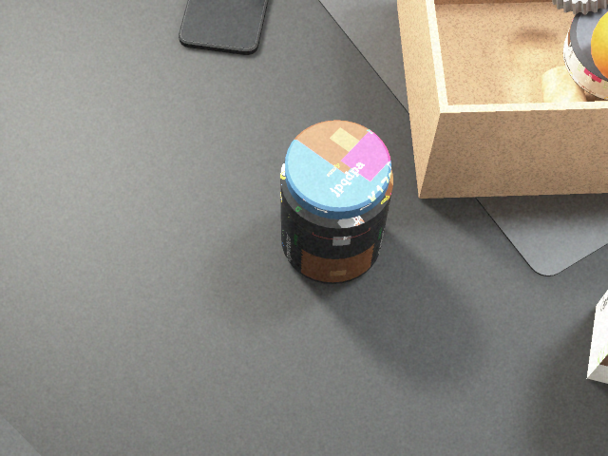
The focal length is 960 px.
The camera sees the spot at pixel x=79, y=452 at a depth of 665 mm.
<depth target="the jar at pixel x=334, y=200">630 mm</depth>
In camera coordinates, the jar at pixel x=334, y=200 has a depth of 630 mm.
